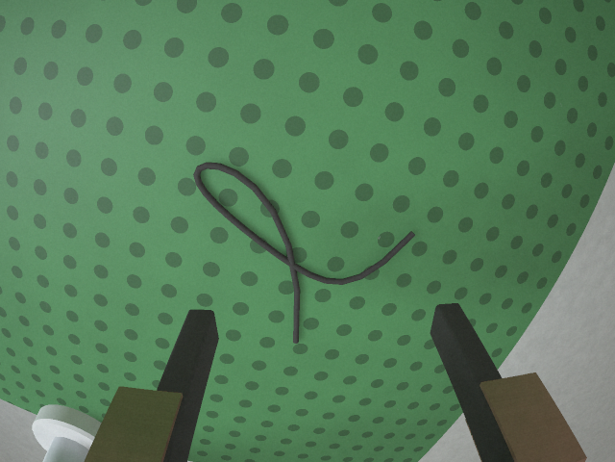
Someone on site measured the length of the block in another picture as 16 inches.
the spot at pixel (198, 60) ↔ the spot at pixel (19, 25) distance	4.2 inches
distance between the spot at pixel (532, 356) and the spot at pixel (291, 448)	70.6 inches
